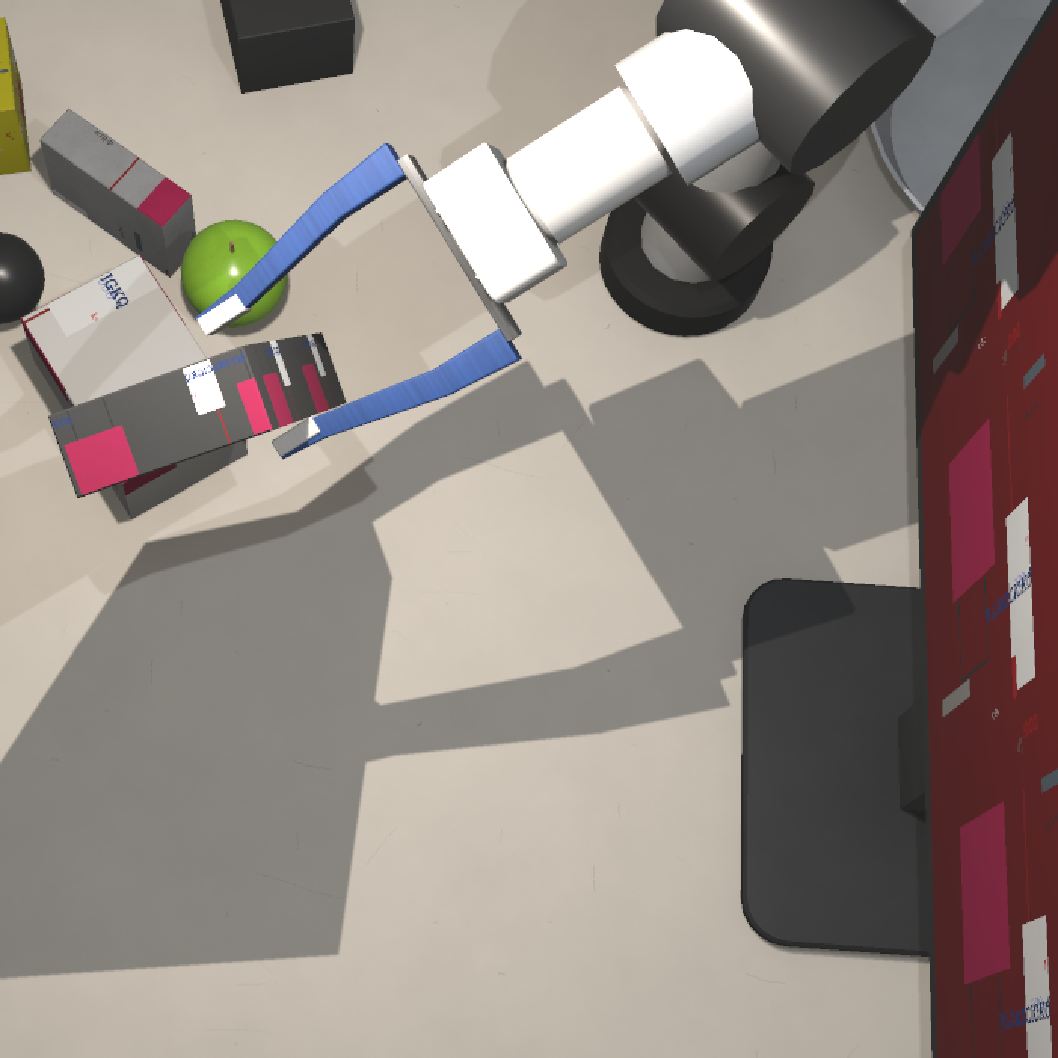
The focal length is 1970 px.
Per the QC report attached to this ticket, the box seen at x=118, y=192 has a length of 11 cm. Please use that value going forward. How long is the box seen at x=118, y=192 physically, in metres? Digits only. 0.11
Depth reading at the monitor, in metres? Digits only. 0.992
